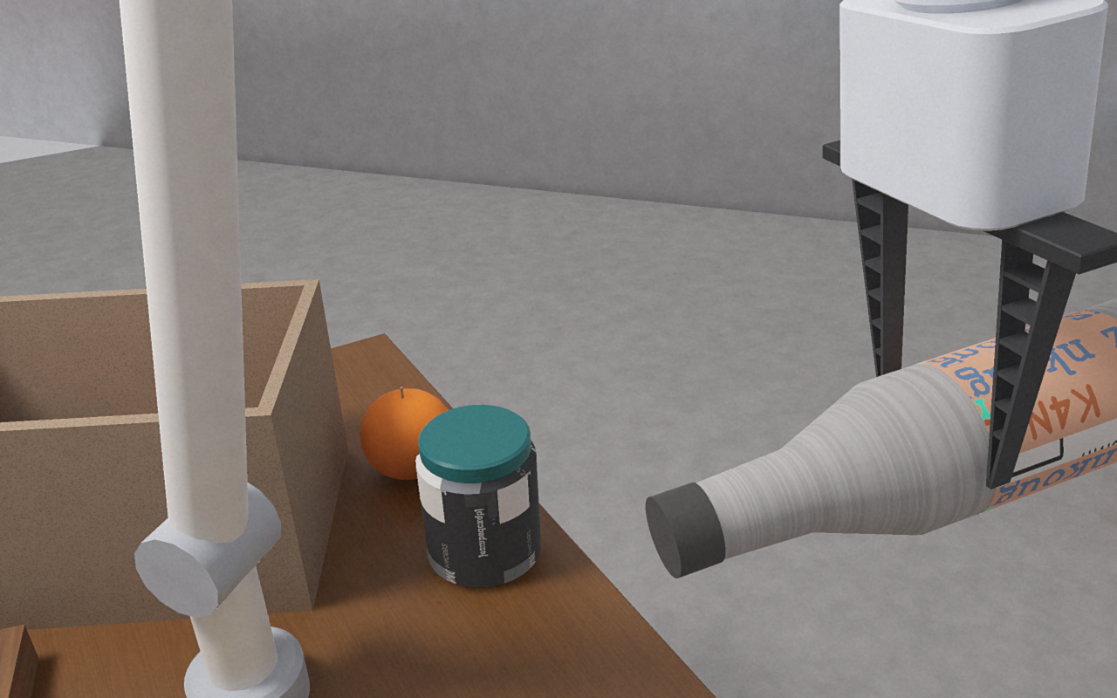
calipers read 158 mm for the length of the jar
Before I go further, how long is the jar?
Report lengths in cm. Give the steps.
True span = 15.8 cm (as stated)
No estimate is needed, so the answer is 15.8 cm.
